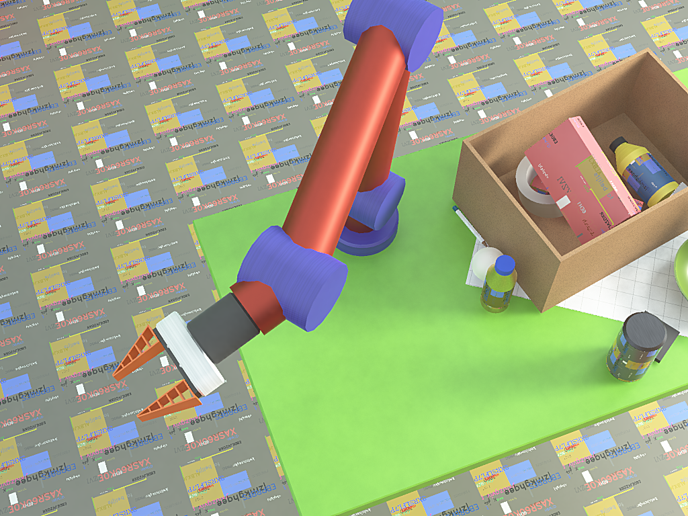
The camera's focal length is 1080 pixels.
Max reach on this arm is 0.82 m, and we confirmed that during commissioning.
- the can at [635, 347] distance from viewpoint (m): 1.61
